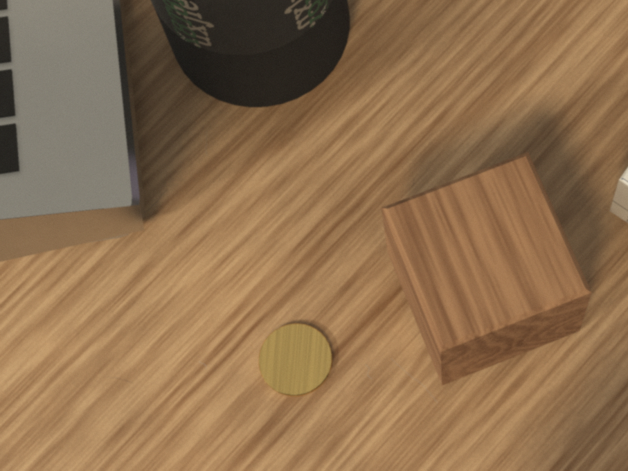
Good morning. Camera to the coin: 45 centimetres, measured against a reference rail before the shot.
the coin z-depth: 45 centimetres.
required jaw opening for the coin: 2.2 centimetres.
